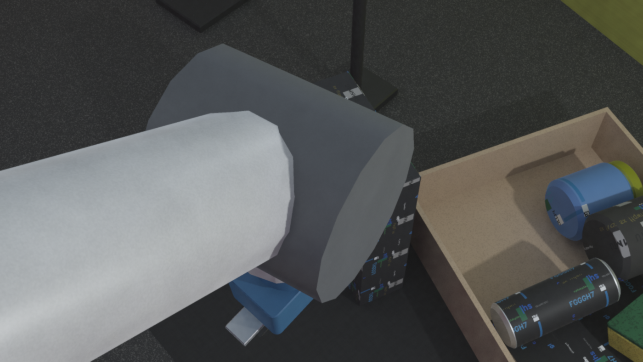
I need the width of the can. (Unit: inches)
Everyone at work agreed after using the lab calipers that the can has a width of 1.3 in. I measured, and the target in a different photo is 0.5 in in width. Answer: 1.3 in
